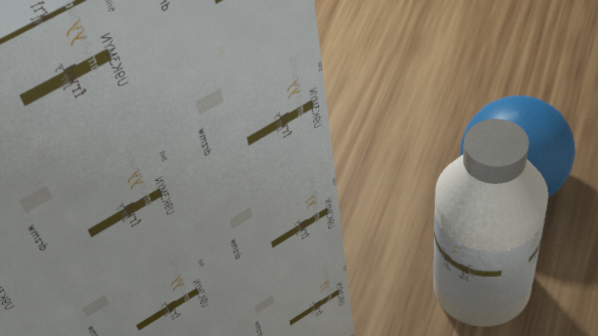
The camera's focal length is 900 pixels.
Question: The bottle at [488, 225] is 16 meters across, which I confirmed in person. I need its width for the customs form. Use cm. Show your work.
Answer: 16 meters can't be right, so I'll go by the picture.
Depth ≈ 45.8 cm
Opposite edges: (435, 220), (543, 223)
Apparent span = √((543 - 435)² + (223 - 220)²) = 108 px
Actual span = depth · apparent span / focal length = 45.8 · 108 / 900 = 5.5 cm
